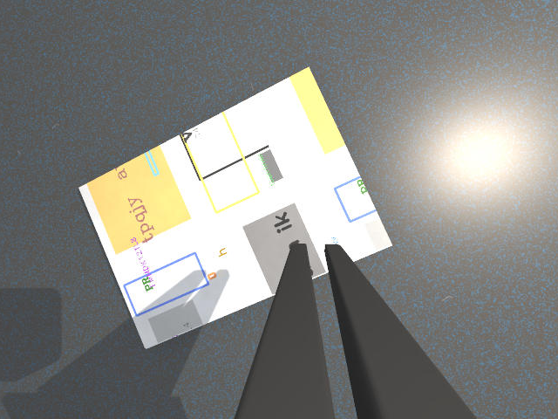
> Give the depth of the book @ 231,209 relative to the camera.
Roughly 0.257m from the viewpoint.
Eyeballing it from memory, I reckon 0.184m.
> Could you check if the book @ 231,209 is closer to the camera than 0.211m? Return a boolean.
false
